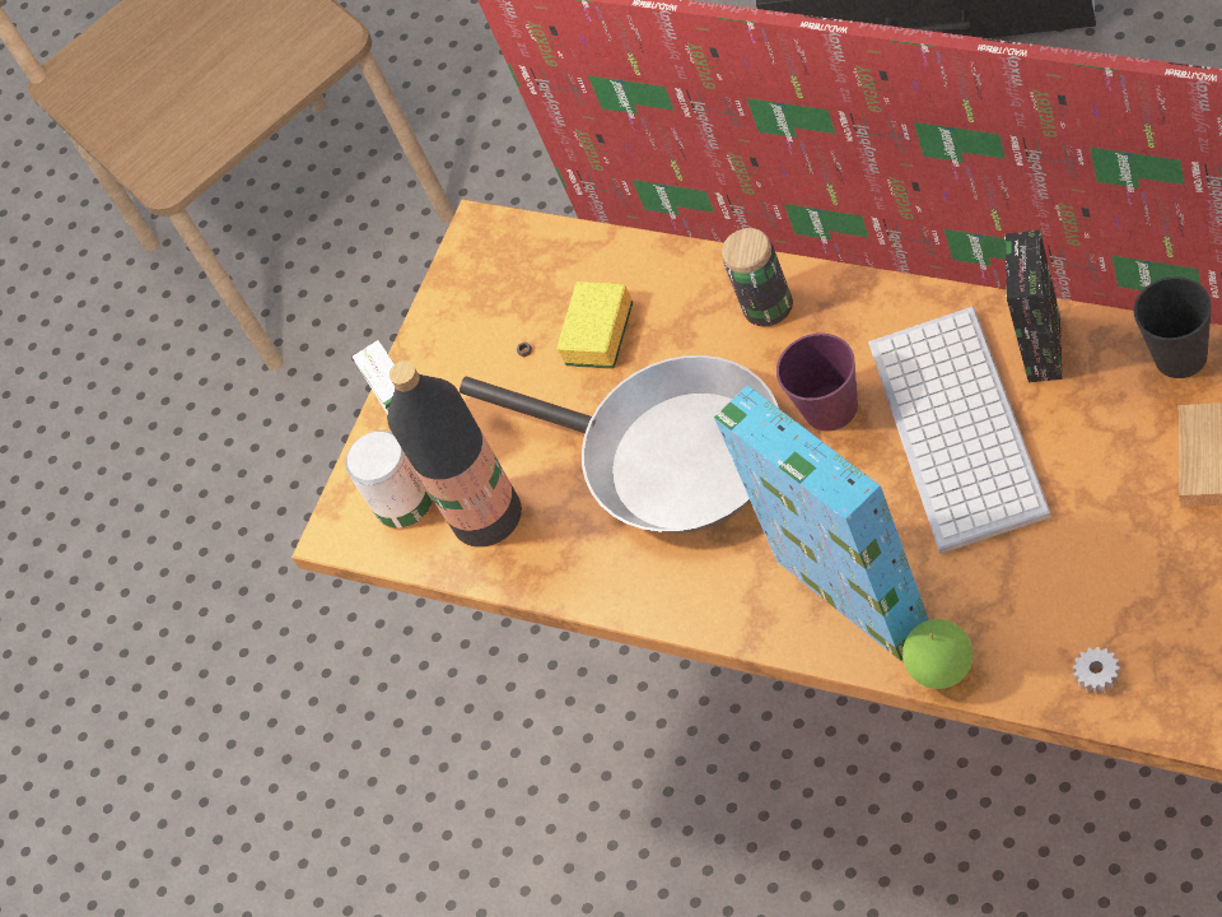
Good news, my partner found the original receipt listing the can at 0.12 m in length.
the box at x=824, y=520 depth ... 2.83 m
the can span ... 0.12 m
